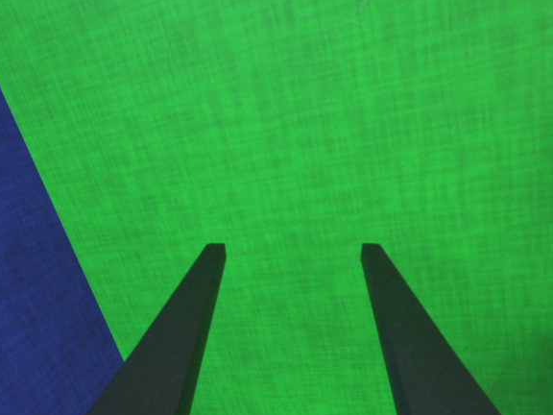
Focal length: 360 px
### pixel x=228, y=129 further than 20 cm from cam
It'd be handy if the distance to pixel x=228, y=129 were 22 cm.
Nope.

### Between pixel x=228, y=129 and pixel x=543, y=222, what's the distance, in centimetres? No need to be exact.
13 cm.

